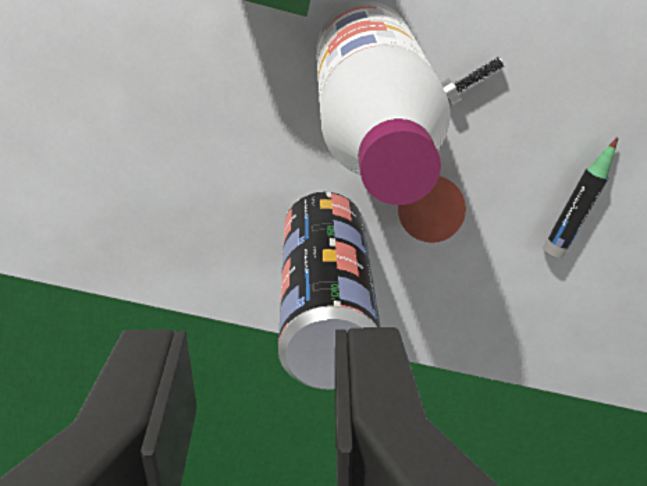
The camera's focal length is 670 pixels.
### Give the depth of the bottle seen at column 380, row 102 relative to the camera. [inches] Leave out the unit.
10.3

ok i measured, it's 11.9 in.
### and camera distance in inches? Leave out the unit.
11.9

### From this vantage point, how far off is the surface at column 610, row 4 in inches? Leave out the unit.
17.3

